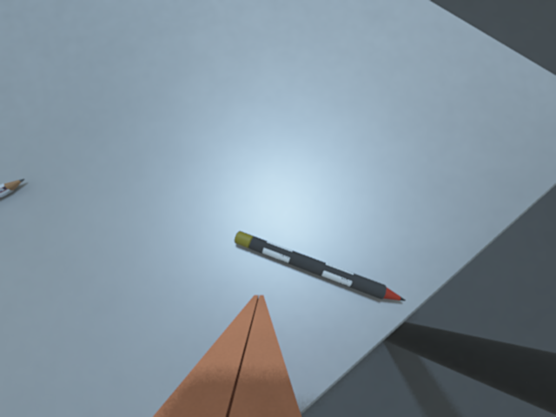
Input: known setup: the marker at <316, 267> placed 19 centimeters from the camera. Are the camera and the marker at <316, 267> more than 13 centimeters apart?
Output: yep
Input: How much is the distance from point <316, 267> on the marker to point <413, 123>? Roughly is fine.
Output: 21 centimeters
